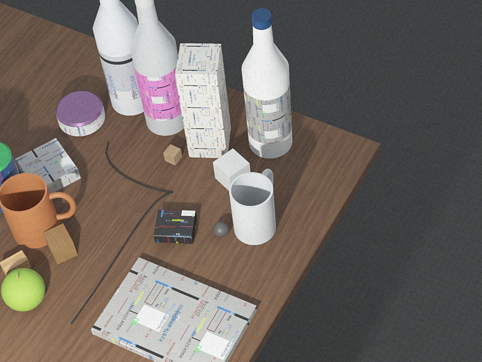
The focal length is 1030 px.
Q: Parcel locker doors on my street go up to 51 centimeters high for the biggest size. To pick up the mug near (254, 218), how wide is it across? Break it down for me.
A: Distance from the camera ~ 162.3 cm
Edges: (231, 208), (274, 206)
Apparent span = sqrt((274 - 231)**2 + (208 - 206)**2) = 43 px
True span = distance from the camera * apparent span / focal length = 162.3 * 43 / 1030 = 6.8 cm
